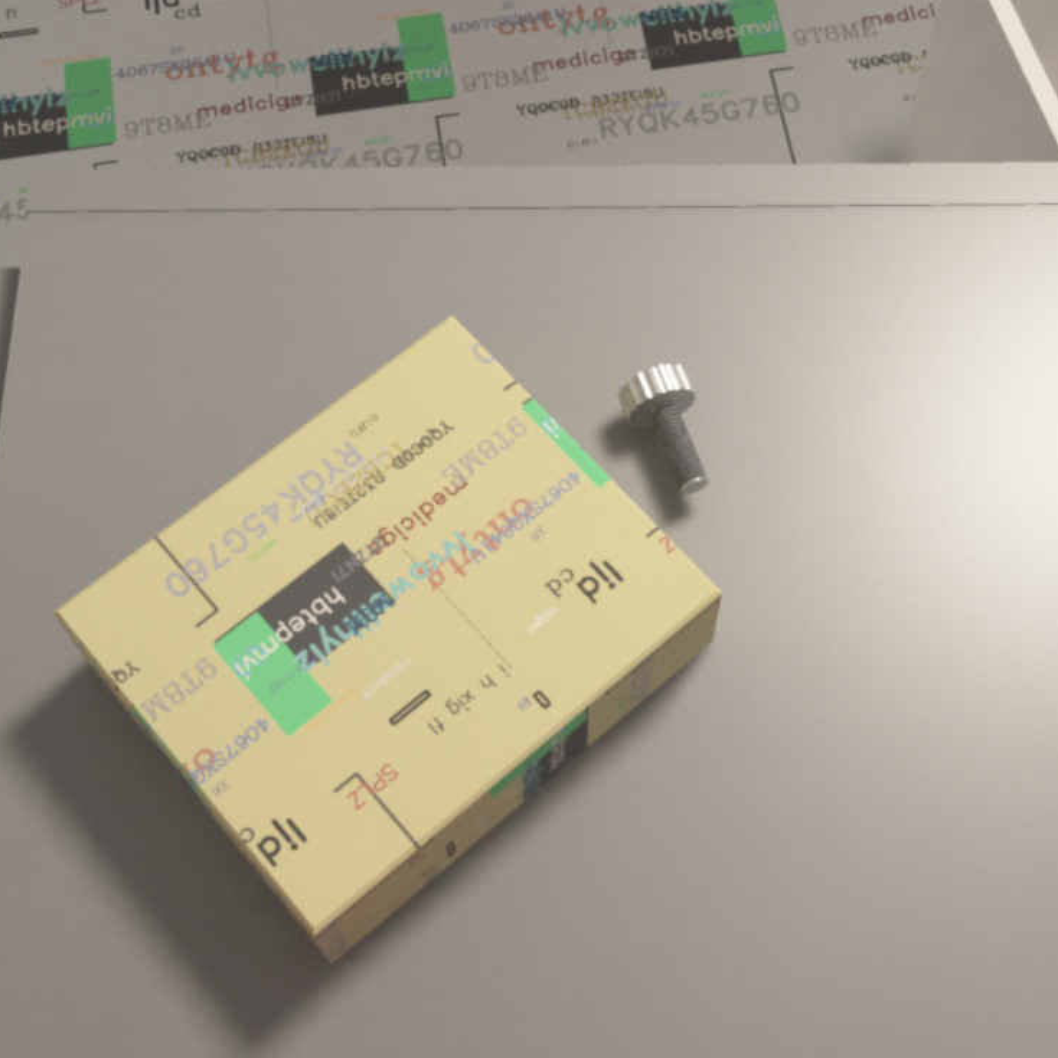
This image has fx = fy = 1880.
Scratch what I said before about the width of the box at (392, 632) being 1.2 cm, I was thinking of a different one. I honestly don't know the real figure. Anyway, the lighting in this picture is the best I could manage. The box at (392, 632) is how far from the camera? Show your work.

Real size ≈ 9.1 cm
Edge pixels: (190, 789), (594, 463)
Size in the image = sqrt((594 - 190)^2 + (789 - 463)^2) = 519 px
Depth = focal length * real size / size in the image = 1880 * 9.1 / 519 = 33.0 cm
